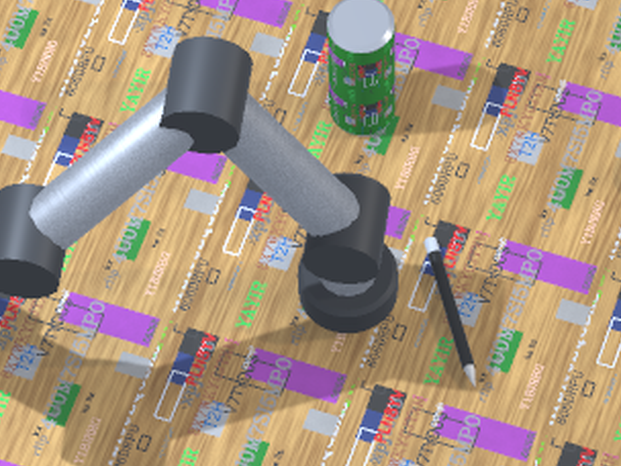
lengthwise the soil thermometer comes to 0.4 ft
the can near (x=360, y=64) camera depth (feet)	11.3
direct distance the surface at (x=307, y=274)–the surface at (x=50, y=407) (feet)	0.7
